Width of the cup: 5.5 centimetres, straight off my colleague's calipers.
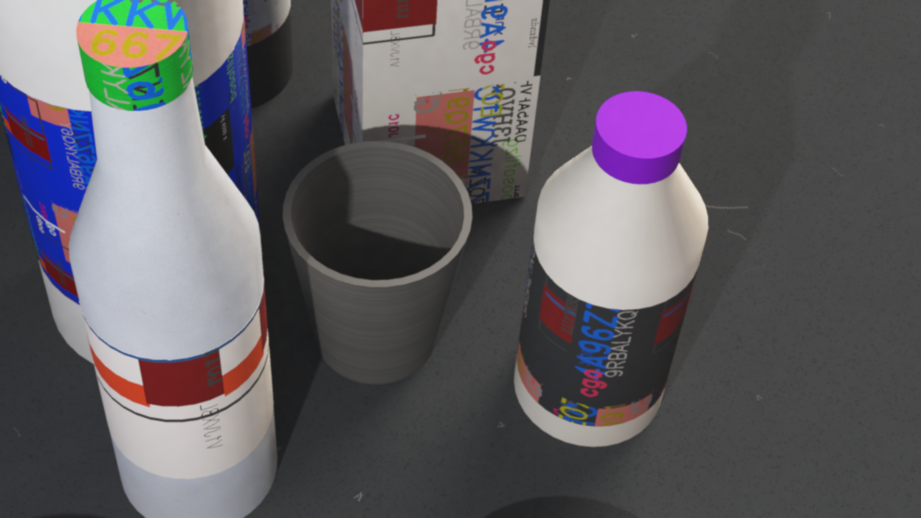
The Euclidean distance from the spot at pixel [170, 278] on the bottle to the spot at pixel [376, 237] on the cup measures 14.8 centimetres.
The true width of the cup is 5.5 centimetres.
